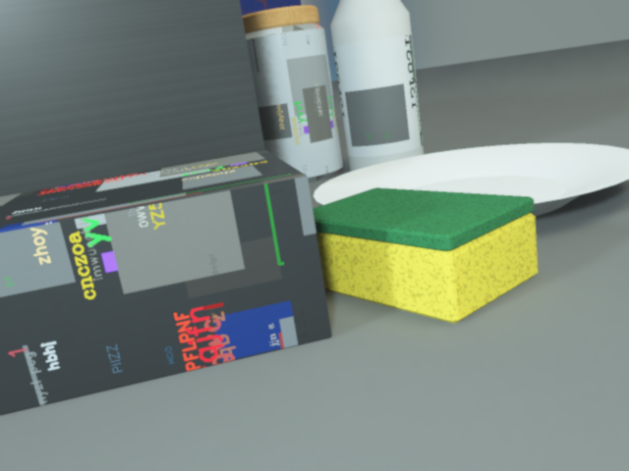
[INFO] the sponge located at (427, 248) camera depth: 211 mm
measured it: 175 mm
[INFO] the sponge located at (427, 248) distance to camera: 175 mm
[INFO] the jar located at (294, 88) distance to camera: 420 mm
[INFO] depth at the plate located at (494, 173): 354 mm
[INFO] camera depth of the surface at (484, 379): 145 mm
